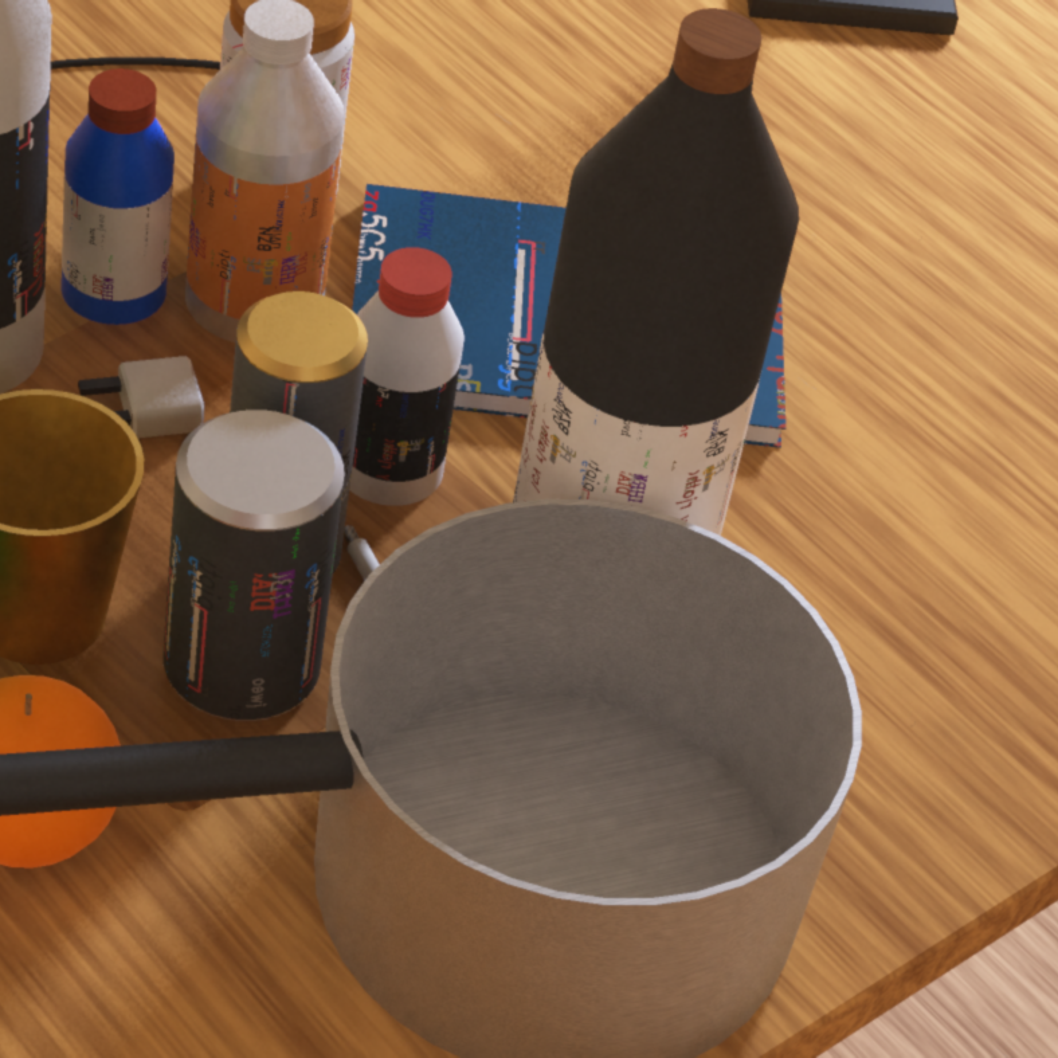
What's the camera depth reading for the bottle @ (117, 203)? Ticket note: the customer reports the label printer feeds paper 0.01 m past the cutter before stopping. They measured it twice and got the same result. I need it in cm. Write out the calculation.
Real size ≈ 4.8 cm
Edge pixels: (63, 194), (170, 198)
Size in the image = √((170 - 63)² + (198 - 194)²) = 107 px
Focal length ≈ 3100 px
Distance = focal length · real size / size in the image = 3100 · 4.8 / 107 = 139.1 cm
